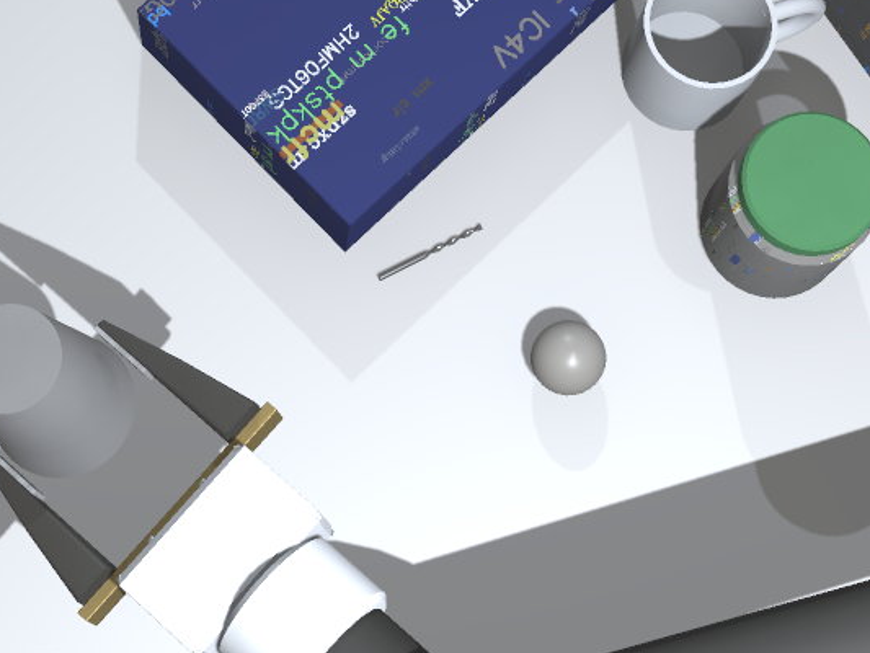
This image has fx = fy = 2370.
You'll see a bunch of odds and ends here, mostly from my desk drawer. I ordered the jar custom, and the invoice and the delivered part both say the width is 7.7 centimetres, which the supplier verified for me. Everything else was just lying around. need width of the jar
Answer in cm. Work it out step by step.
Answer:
Real size = 7.7 cm, as given
So the width is 7.7 cm.
